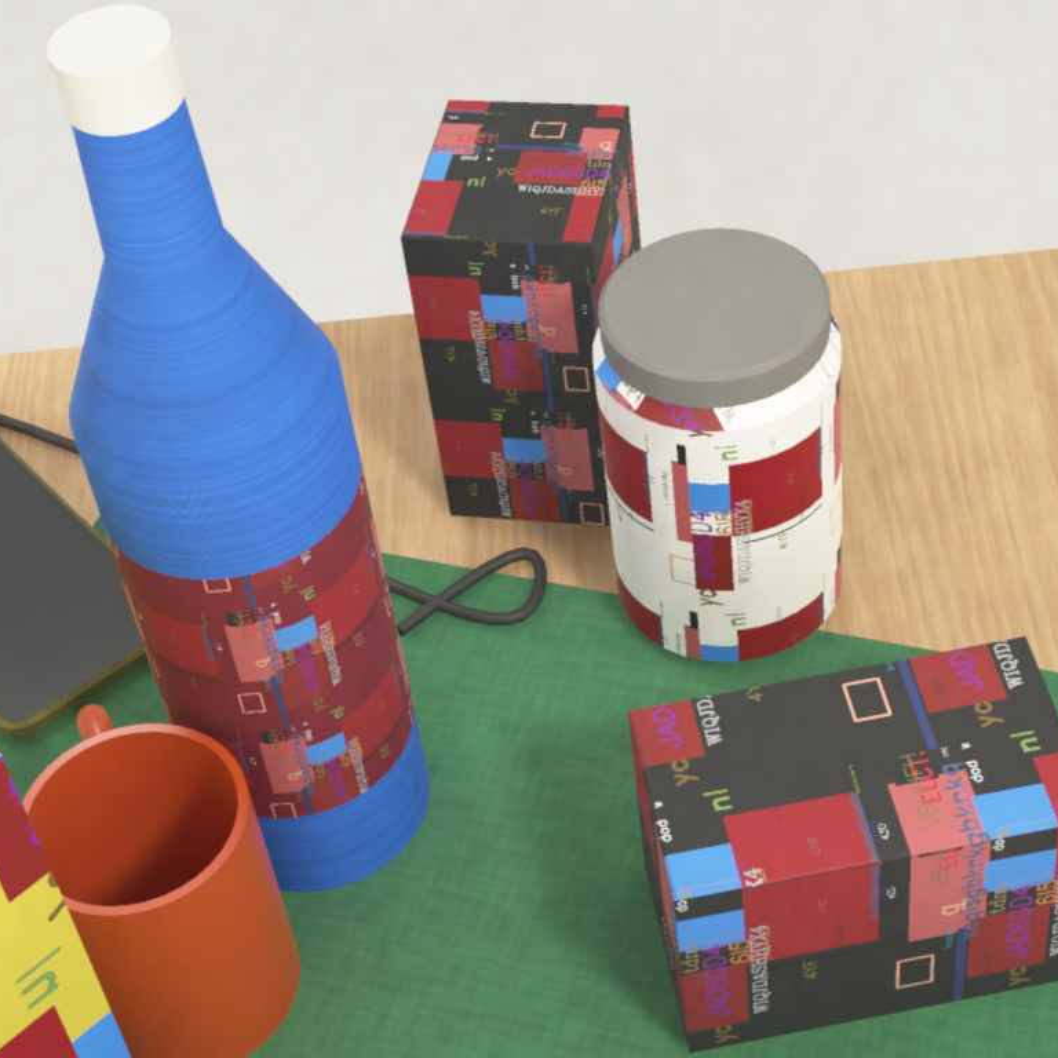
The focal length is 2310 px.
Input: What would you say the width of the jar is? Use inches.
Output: Approx. 3 inches.
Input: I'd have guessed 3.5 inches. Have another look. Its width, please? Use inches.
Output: Approx. 3 inches.
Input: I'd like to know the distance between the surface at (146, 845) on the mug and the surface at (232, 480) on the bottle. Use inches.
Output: Approx. 6.4 inches.
